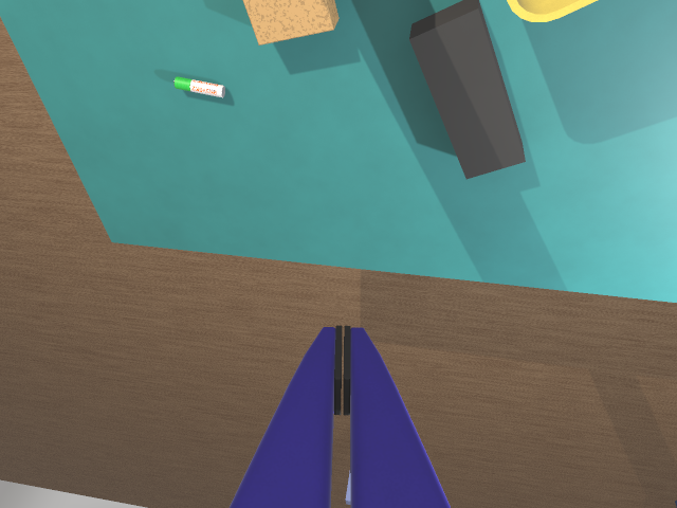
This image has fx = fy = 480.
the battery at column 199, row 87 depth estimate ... 43 cm
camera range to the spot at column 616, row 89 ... 38 cm
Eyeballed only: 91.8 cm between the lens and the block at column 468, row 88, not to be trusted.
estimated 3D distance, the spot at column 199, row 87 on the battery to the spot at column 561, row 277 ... 41.9 cm
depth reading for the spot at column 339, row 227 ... 53.4 cm
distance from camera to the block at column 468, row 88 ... 36.9 cm
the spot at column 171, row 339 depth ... 218.3 cm
